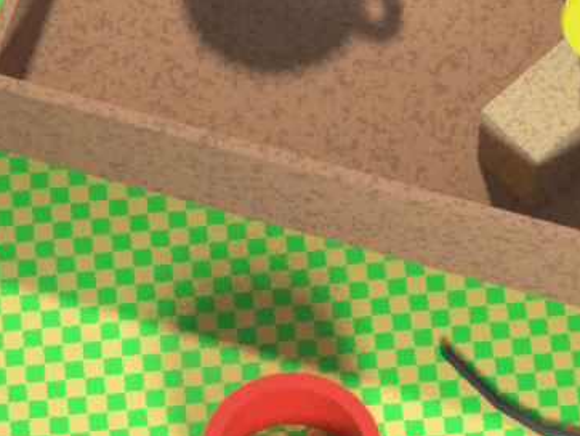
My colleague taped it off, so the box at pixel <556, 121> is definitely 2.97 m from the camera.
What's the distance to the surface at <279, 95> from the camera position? 3.07 m
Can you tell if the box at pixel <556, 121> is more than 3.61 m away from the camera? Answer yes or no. no
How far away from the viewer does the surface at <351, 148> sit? 3.05 m
